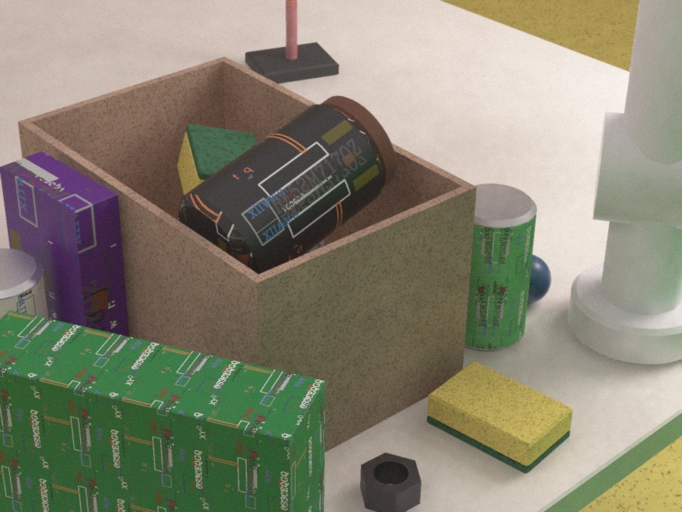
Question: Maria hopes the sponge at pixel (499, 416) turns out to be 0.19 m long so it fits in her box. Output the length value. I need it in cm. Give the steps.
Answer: Depth ≈ 101.0 cm
Endpoints: (440, 386), (558, 445)
Apparent size = sqrt((558 - 440)^2 + (445 - 386)^2) = 132 px
Focal length ≈ 1380 px
Real size = depth * apparent size / focal length = 101.0 * 132 / 1380 = 9.7 cm
